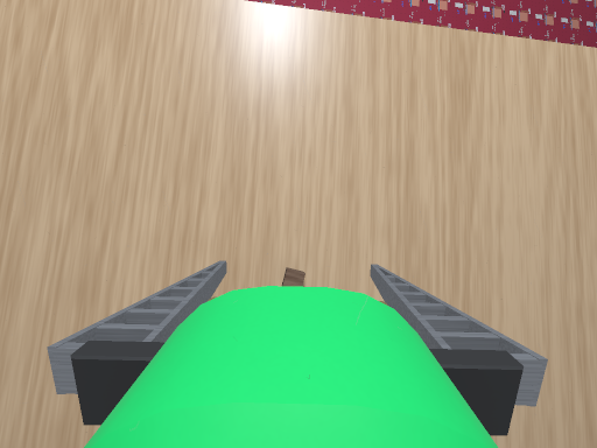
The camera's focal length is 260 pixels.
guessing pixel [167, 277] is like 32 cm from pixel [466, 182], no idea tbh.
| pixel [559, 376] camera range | 32 cm |
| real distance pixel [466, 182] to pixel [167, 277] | 38 cm |
